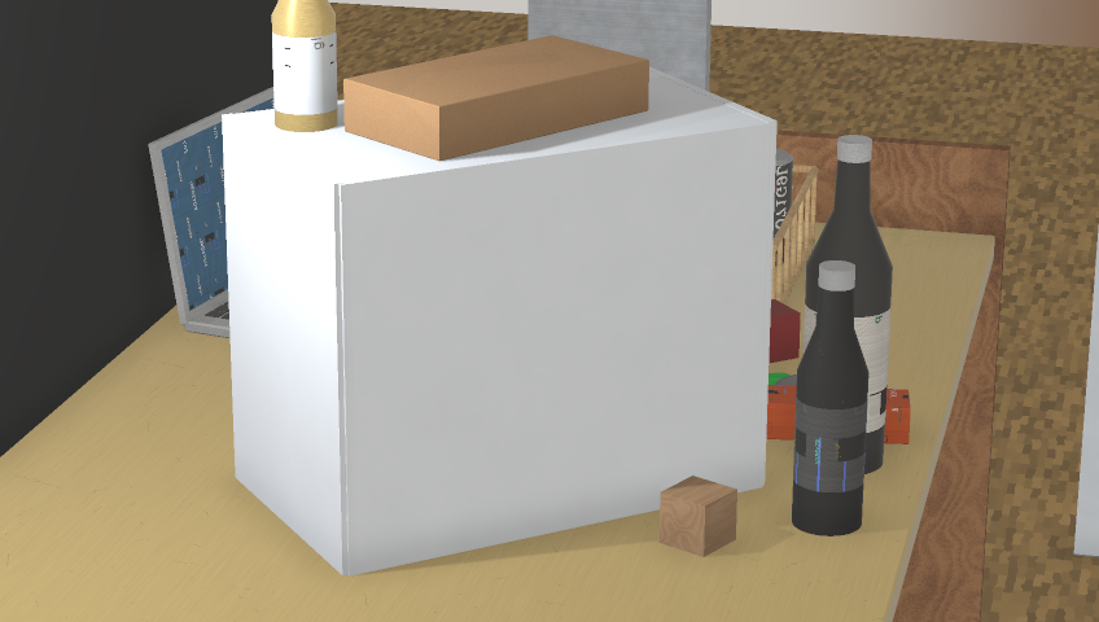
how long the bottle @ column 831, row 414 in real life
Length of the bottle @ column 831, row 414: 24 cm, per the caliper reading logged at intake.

24 cm.

